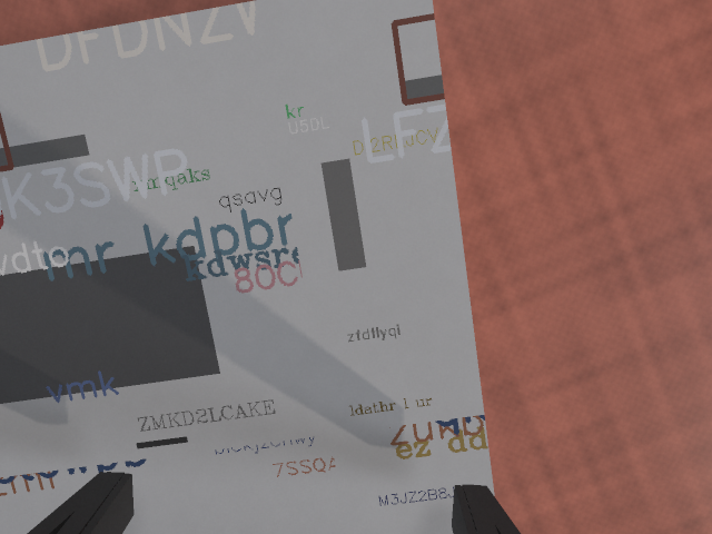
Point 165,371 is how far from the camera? 11.8 cm.
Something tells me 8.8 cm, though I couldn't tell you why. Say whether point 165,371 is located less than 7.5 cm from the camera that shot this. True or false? False.
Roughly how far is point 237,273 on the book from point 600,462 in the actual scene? 9.1 cm.
